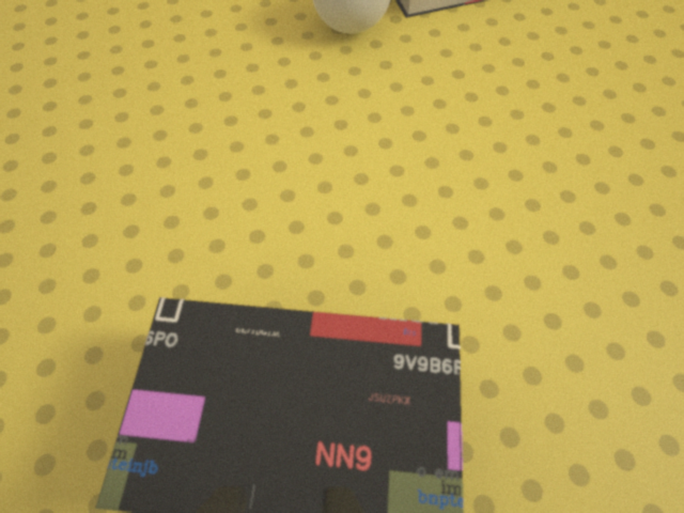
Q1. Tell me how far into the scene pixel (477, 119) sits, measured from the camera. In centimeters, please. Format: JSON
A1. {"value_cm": 22.2}

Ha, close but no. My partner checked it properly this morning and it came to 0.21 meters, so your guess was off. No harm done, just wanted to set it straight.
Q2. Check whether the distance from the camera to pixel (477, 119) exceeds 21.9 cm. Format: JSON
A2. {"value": false}

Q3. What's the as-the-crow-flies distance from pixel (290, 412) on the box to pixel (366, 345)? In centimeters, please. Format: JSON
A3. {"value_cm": 2.6}

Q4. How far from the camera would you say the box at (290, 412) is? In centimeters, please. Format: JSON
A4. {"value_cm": 11.7}

